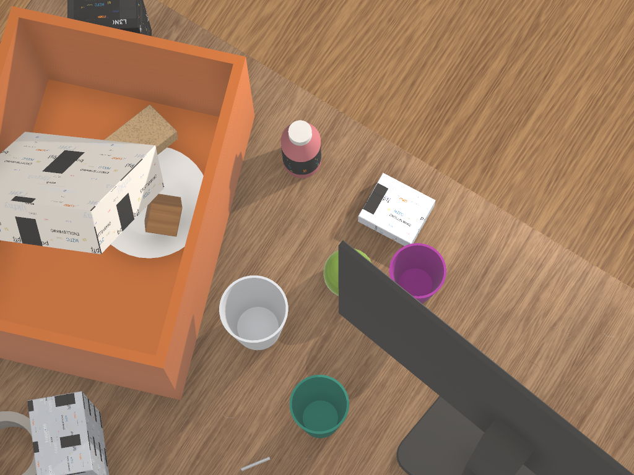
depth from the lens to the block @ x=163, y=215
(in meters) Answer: 2.16 m
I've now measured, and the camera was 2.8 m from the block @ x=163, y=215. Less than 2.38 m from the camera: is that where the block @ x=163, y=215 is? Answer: No
